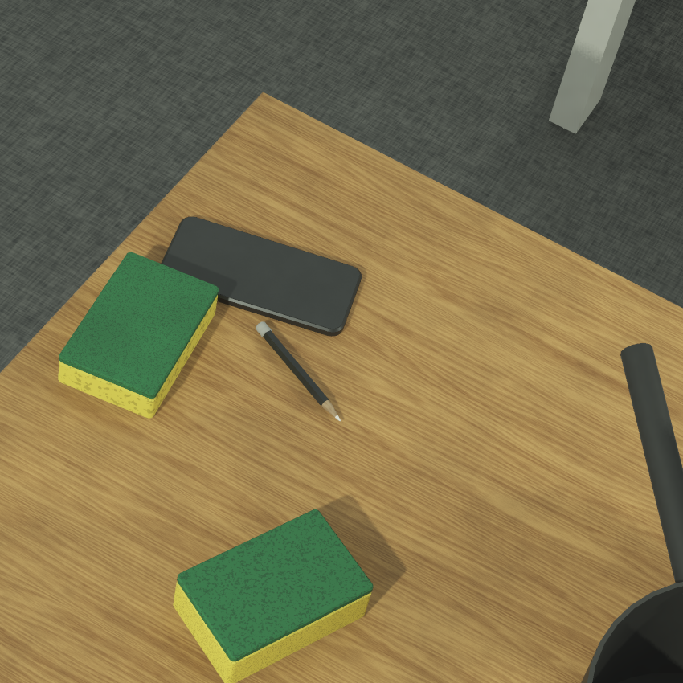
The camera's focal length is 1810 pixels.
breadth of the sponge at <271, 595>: 3 in.
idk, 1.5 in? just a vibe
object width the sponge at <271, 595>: 3 in.
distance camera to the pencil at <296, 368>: 51.3 in.
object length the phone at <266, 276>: 5.6 in.
